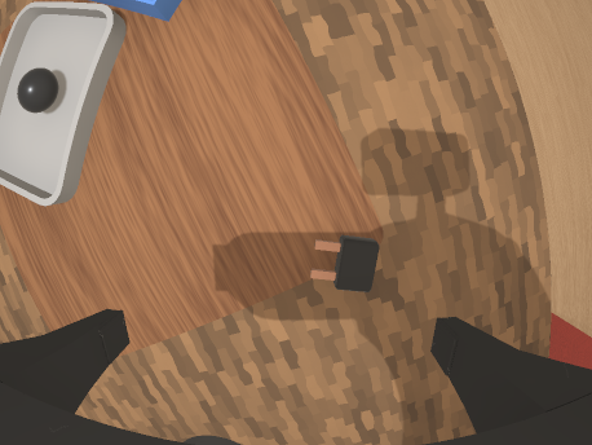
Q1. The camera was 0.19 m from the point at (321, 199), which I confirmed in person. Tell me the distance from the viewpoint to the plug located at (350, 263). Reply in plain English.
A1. The plug located at (350, 263) has a depth from the camera of 0.179 m.

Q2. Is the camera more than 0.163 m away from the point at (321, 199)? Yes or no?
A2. Yes

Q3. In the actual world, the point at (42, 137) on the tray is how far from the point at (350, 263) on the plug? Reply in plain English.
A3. The direct distance between the point at (42, 137) on the tray and the point at (350, 263) on the plug works out to 0.238 m.

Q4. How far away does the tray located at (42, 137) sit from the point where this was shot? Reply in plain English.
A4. The tray located at (42, 137) sits 0.178 m from the camera.

